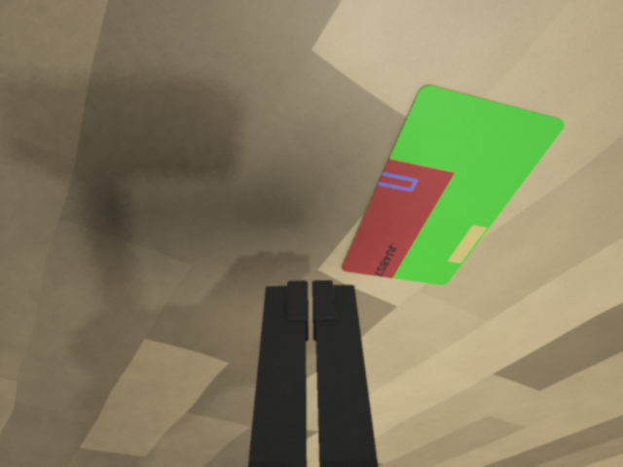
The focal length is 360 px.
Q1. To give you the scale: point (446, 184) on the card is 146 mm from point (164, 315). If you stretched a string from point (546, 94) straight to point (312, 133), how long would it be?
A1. 76 mm

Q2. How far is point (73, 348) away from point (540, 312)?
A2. 255 mm

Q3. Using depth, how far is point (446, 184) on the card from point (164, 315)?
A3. 146 mm

